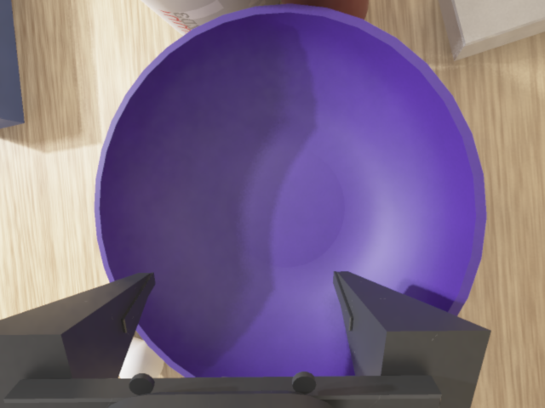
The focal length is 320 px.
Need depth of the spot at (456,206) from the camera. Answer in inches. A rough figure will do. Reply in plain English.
Roughly 5 inches from the viewpoint.

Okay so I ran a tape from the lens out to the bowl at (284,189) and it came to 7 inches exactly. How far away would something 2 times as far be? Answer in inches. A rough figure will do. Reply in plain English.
That comes to 14 inches.

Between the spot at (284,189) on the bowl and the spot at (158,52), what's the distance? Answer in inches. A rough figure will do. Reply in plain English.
5 inches

